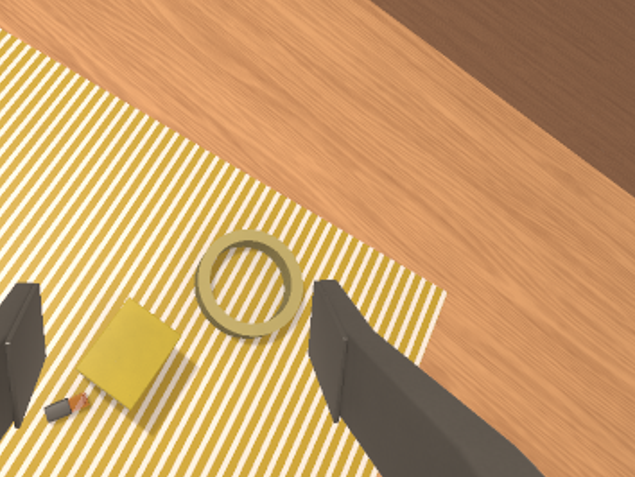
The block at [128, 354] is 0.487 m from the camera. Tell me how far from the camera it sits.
The range from the camera to the block at [128, 354] is 0.487 m.
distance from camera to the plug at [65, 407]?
The distance between the lens and the plug at [65, 407] is 0.525 m.
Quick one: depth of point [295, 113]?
Relative to the camera, point [295, 113] sits at a depth of 0.722 m.
